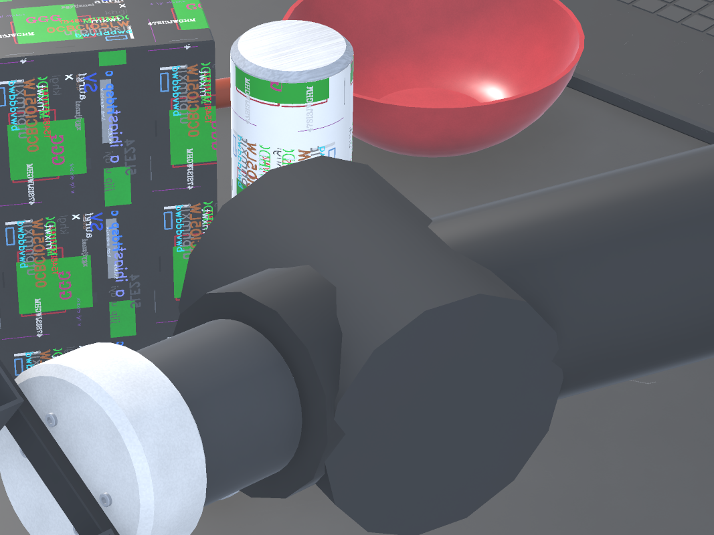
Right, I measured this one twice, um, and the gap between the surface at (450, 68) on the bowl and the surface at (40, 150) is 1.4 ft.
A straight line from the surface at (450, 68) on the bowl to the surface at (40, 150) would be 1.4 ft long.
